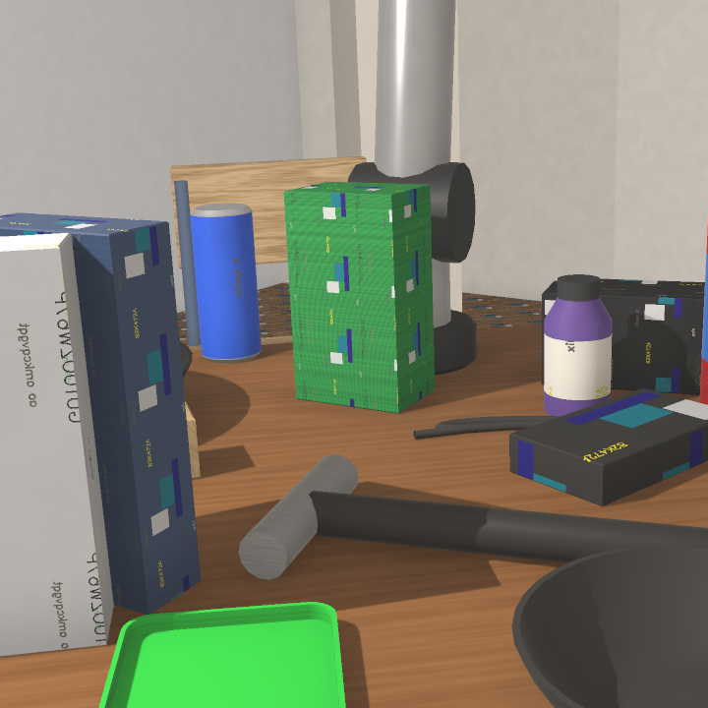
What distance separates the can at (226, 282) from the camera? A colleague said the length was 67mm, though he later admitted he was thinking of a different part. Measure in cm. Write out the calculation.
True size ≈ 13.7 cm
Opposite edges: (220, 204), (231, 362)
Size in the image = √((231 - 220)² + (362 - 204)²) = 158 px
Focal length ≈ 1070 px
Depth = focal length · true size / size in the image = 1070 · 13.7 / 158 = 92.8 cm
